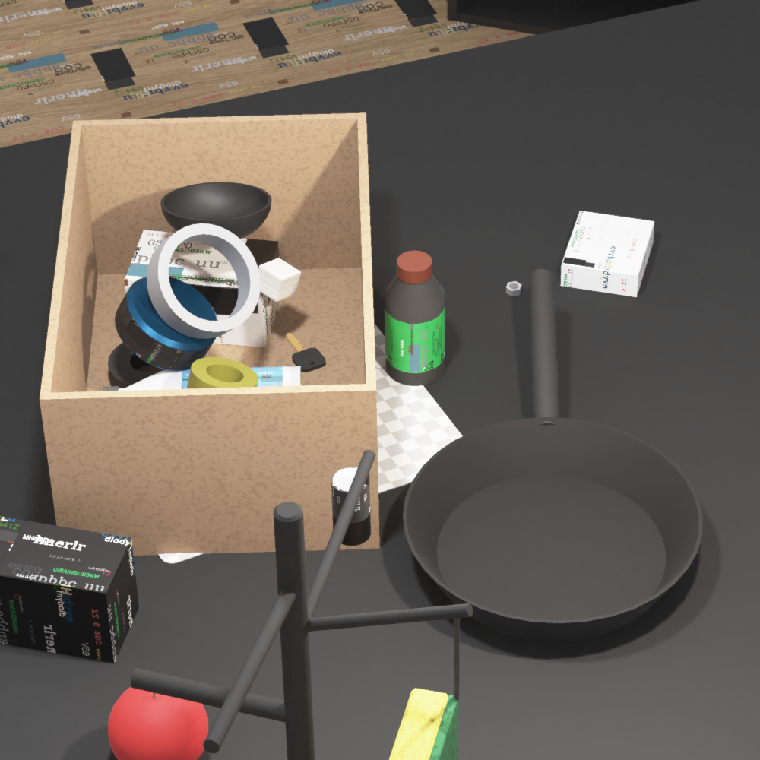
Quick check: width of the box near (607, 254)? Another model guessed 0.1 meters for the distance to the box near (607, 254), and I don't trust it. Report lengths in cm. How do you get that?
Depth: about 230.7 cm
Opposite edges: (567, 247), (647, 259)
Size in the image = sqrt((647 - 567)^2 + (259 - 247)^2) = 81 px
Focal length: about 2510 px
Physical size = depth * size in the image / focal length = 230.7 * 81 / 2510 = 7.4 cm
